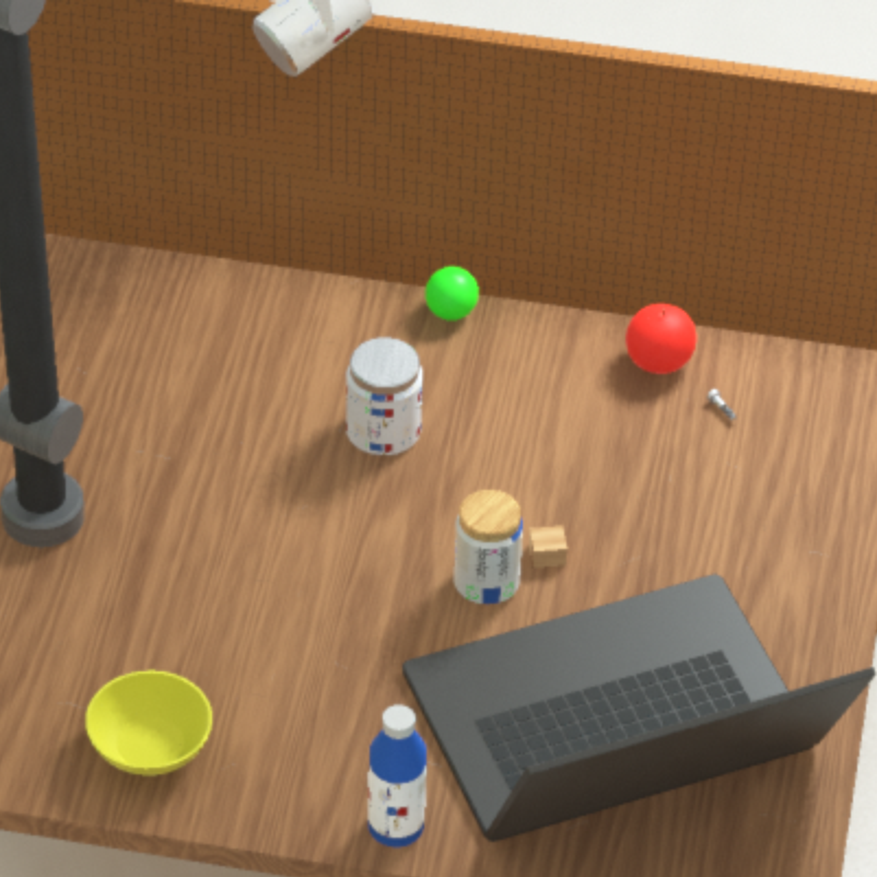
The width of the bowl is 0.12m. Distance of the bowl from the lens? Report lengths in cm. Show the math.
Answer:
Actual size = 12.0 cm (from the question)
Edge pixels: (86, 722), (211, 722)
Size in the image = 211 − 86 = 125 px
Focal length ≈ 4060 px
Depth = focal length × actual size ÷ size in the image = 4060 × 12.0 ÷ 125 = 389.8 cm
